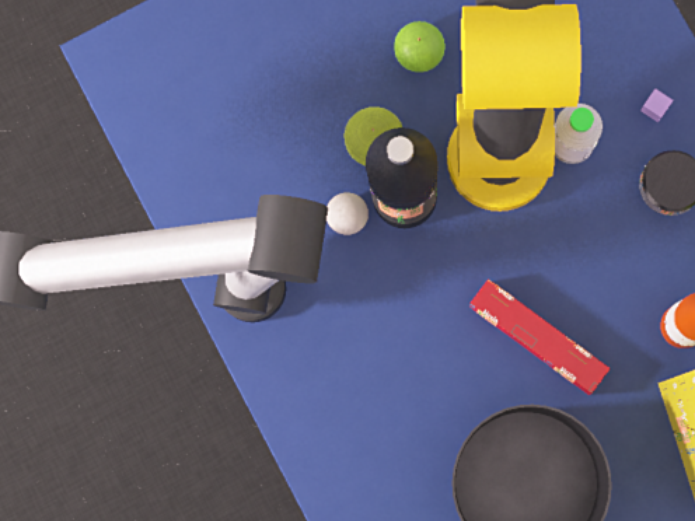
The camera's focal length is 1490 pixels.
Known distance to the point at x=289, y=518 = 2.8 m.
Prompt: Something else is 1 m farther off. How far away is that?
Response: 3.8 m

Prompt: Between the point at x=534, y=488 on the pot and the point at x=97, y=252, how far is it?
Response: ~0.73 m

